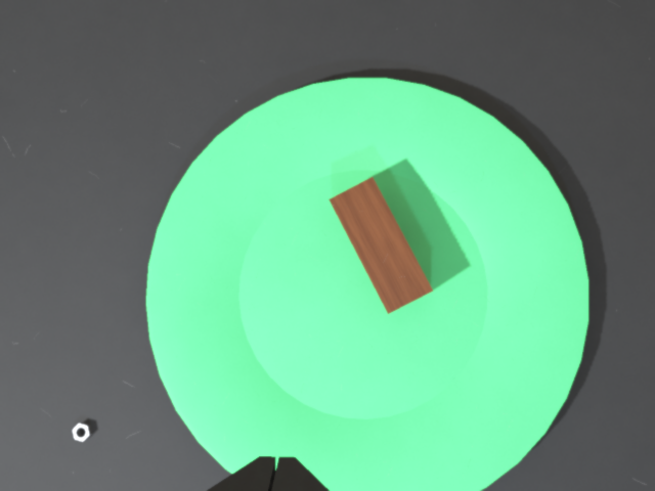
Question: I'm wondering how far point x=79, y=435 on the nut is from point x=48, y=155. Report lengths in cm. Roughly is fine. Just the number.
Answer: 18

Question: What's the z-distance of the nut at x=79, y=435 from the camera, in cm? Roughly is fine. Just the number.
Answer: 40

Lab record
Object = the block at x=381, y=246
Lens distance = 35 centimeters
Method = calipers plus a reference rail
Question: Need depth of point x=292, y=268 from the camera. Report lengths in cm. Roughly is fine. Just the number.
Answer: 38

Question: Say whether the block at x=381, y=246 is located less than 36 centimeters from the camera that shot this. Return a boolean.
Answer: true

